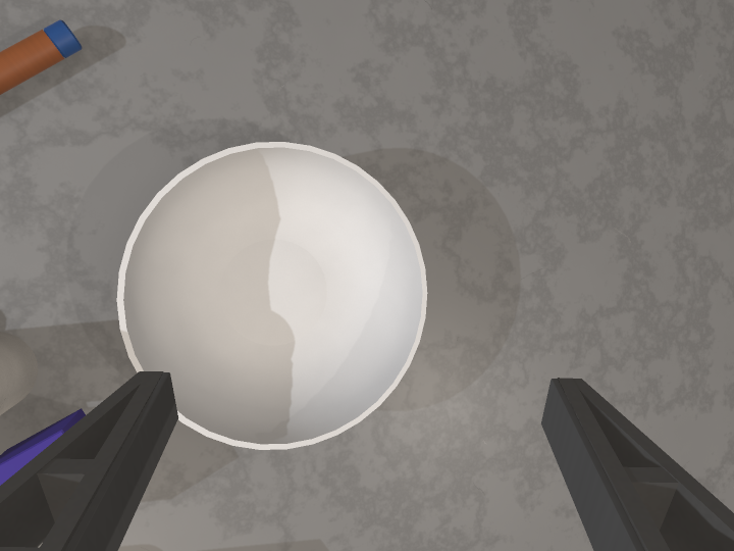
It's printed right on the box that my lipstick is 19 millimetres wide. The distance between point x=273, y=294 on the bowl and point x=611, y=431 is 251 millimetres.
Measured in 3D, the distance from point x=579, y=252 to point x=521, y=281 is 51 millimetres.
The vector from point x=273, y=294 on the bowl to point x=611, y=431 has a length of 251 millimetres.
